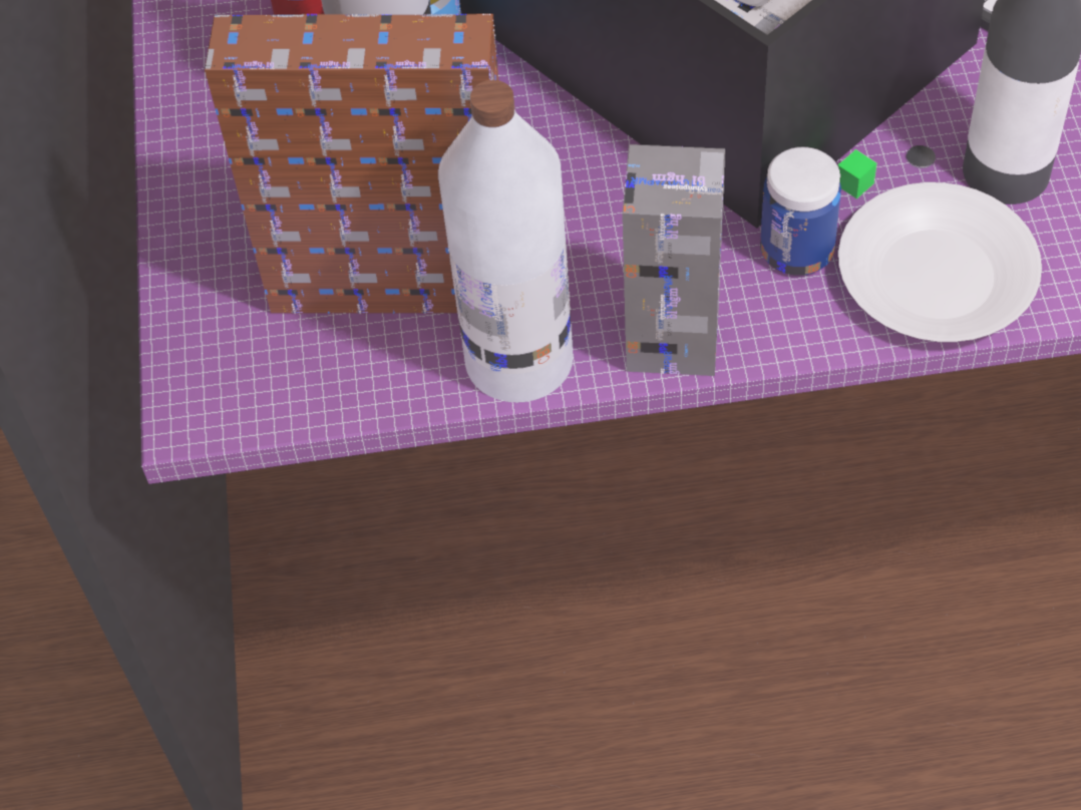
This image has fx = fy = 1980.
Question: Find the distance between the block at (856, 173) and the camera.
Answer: 1.69 m.

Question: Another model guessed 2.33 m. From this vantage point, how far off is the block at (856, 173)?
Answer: 1.69 m.

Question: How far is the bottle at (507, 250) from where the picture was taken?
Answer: 1.43 m.

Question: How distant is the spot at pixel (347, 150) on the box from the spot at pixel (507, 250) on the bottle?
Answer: 0.15 m.

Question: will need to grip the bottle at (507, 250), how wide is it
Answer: 0.09 m.

